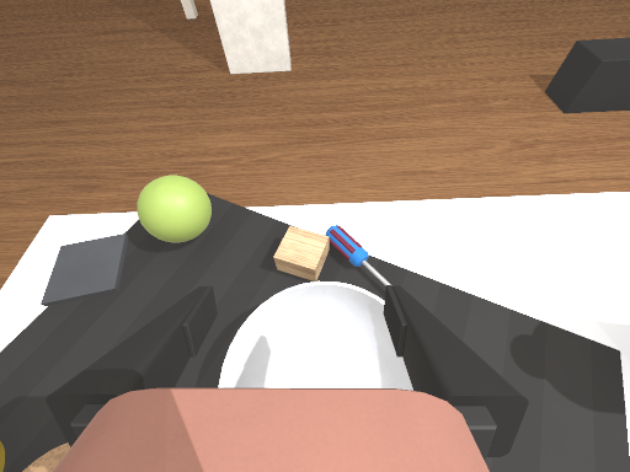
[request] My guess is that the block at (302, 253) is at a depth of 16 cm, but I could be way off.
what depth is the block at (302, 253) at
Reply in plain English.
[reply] The z-distance from the camera to the block at (302, 253) is 25.9 cm.
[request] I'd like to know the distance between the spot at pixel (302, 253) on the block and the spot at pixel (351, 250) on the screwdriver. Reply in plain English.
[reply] The segment joining the spot at pixel (302, 253) on the block and the spot at pixel (351, 250) on the screwdriver has a length of 4.6 cm.
